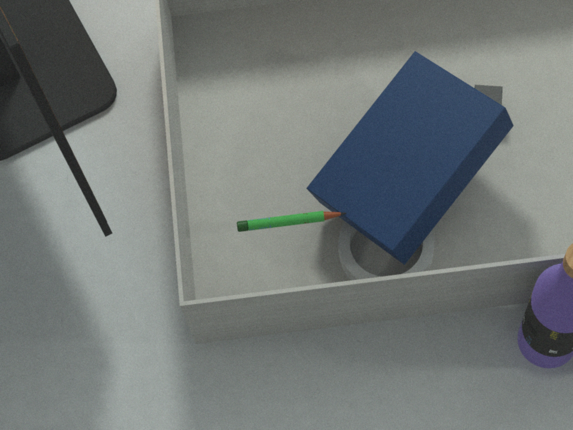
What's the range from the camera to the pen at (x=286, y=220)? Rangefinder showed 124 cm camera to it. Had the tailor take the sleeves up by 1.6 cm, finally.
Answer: From what you told me, 124 cm.
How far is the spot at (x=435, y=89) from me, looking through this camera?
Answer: 126 cm from the camera.
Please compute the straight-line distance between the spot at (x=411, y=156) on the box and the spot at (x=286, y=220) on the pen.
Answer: I get 14 cm.
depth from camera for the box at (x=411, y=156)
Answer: 124 cm from the camera.
